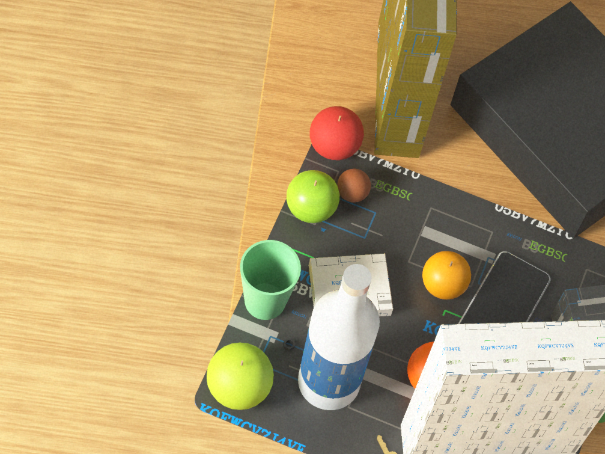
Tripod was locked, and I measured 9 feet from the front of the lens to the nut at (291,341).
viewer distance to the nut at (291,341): 9 feet
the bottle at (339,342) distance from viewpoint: 8.1 feet
